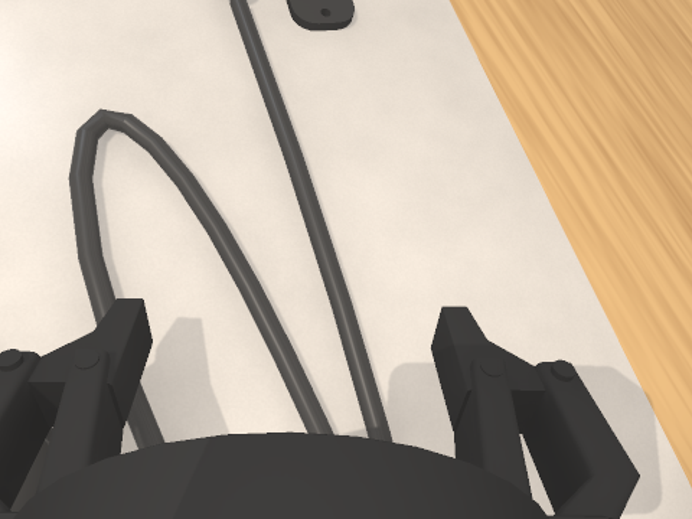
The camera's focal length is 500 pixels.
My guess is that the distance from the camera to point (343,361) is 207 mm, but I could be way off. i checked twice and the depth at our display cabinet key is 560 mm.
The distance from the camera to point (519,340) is 164 mm.
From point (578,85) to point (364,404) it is 162 mm.
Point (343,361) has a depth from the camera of 148 mm.
